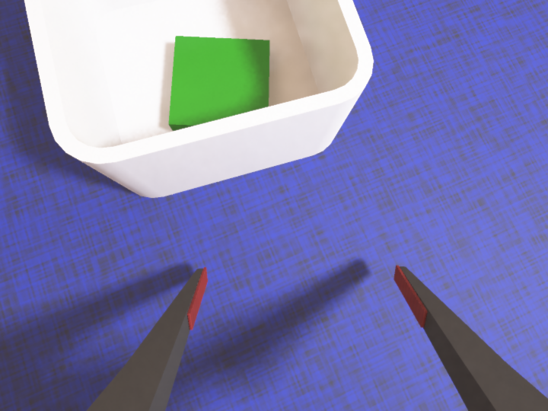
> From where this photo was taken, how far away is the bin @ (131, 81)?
About 158 mm
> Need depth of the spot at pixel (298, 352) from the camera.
About 142 mm
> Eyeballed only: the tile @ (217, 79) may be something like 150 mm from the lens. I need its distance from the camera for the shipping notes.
About 151 mm
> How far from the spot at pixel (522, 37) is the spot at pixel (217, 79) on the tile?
About 168 mm
